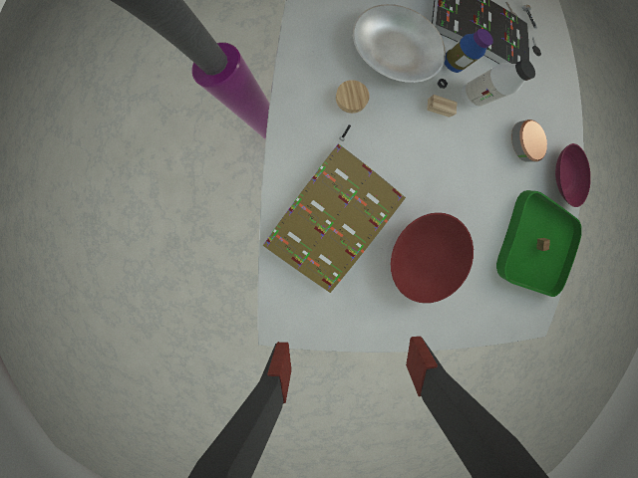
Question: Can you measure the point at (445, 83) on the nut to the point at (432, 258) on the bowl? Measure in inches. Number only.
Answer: 12.6

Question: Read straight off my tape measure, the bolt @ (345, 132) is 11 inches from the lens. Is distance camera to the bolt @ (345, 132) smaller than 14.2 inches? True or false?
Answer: true

